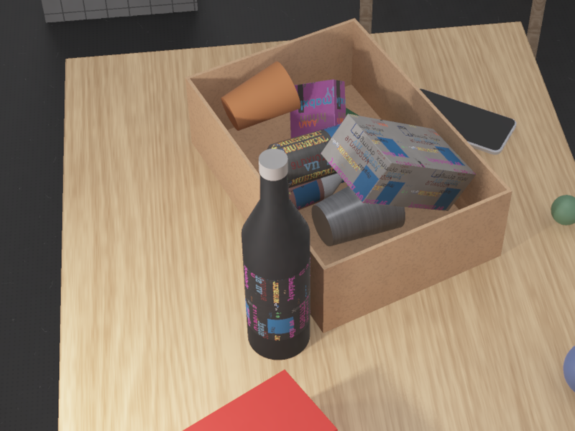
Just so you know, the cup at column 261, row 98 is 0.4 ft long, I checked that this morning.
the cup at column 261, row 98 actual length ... 0.4 ft
